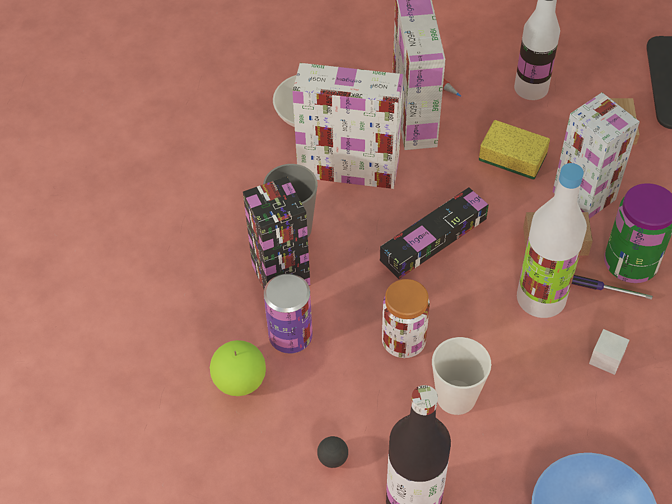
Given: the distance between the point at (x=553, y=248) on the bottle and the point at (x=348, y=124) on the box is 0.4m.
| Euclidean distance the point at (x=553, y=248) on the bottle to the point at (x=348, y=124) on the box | 0.4m |
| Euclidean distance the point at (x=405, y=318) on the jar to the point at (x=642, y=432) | 0.4m |
